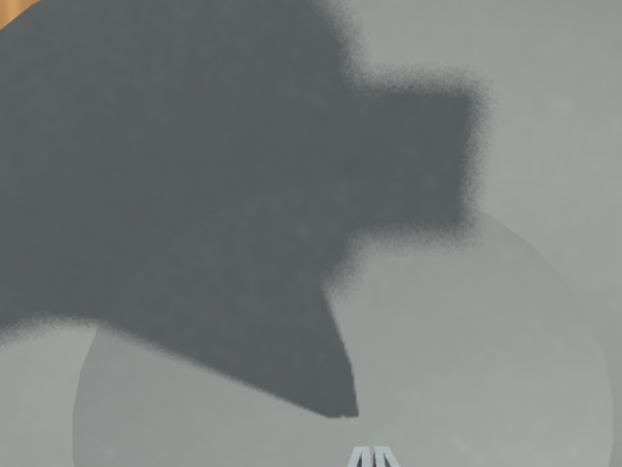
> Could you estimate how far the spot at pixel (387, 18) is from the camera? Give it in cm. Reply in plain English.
Estimated at 11.5 centimetres.
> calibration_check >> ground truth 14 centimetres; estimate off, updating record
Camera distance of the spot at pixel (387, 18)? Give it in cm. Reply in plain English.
It's 14 centimetres, as stated.
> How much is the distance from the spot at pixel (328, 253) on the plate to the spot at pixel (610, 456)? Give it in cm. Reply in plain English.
Straight line: 10.2 centimetres.
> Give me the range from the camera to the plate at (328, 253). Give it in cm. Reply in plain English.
The depth is 16.4 centimetres.
